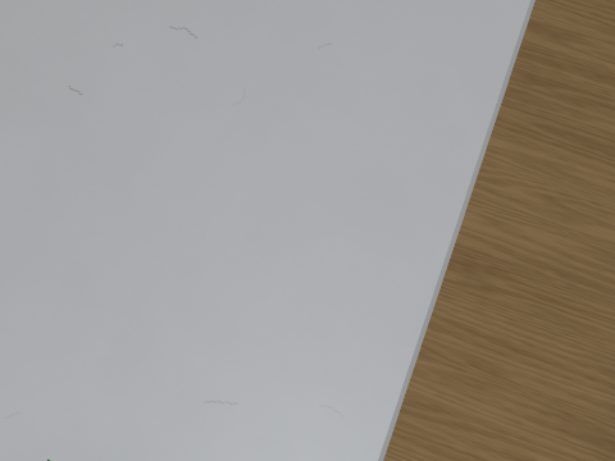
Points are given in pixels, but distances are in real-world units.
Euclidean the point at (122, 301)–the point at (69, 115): 82mm
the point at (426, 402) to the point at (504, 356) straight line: 67mm
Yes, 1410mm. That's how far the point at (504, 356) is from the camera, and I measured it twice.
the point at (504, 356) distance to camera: 1410mm
